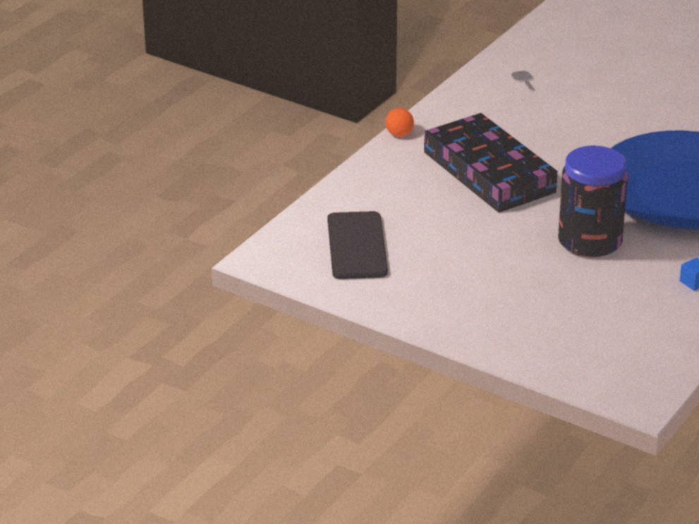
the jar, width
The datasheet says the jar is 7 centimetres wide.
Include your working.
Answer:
Real span ≈ 7.0 cm, as given
So the width is 7.0 cm.
